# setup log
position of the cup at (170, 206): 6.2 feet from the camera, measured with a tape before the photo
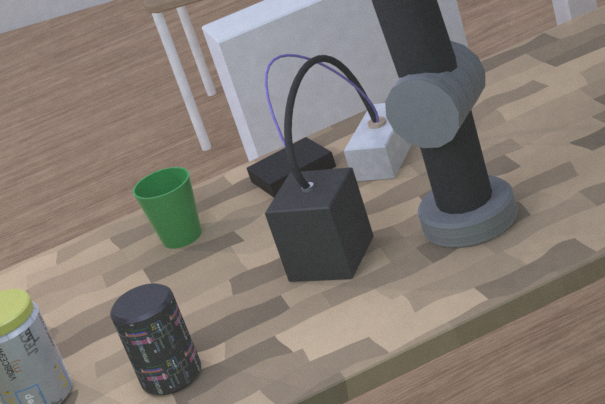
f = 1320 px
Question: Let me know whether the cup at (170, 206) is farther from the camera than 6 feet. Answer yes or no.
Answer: Yes

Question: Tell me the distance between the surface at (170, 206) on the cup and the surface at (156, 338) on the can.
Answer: About 1.2 feet

